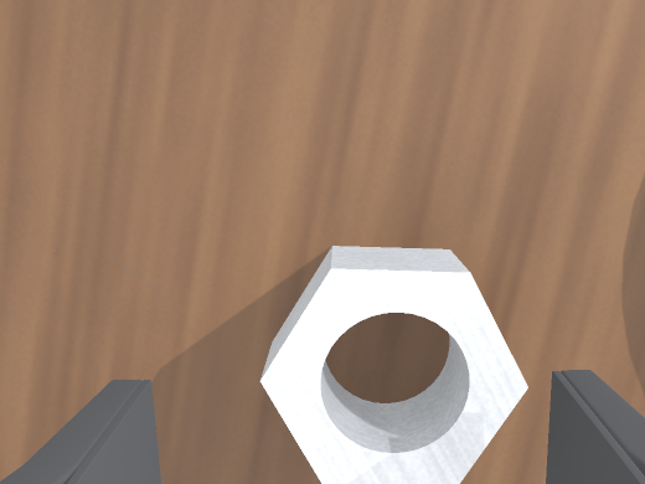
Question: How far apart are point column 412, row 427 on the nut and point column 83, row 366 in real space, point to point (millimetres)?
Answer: Looks like 64 millimeters.

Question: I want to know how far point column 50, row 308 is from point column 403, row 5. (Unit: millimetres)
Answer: Roughly 86 millimeters.

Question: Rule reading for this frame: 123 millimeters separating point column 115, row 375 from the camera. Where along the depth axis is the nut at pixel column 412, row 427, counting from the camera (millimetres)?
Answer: The depth is 111 millimeters.

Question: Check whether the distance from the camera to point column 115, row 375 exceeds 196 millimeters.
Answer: nope

